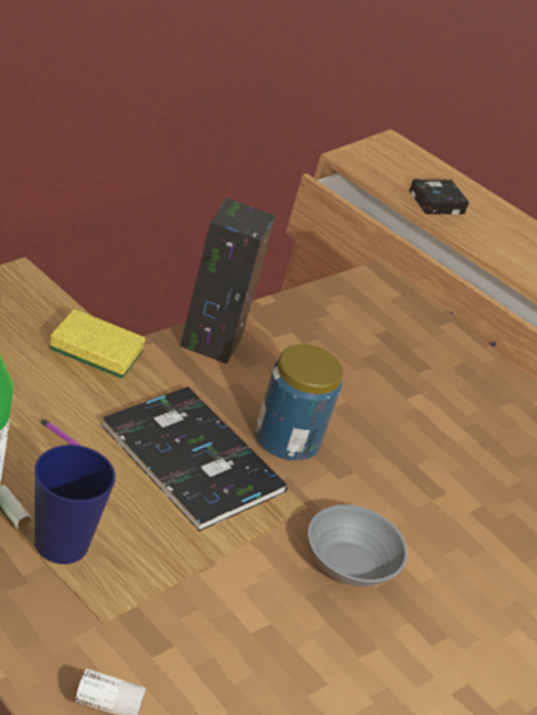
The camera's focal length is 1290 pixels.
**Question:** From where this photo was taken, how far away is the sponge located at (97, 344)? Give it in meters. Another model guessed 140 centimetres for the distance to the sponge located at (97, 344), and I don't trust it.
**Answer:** 1.63

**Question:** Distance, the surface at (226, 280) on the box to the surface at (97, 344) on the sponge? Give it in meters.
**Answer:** 0.18

